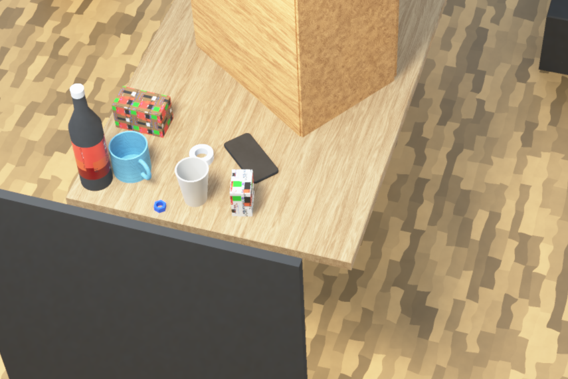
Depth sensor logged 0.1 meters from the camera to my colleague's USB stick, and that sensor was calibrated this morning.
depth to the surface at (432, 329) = 3.6 meters
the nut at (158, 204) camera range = 3 meters
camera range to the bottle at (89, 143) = 3 meters
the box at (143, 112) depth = 3.1 meters
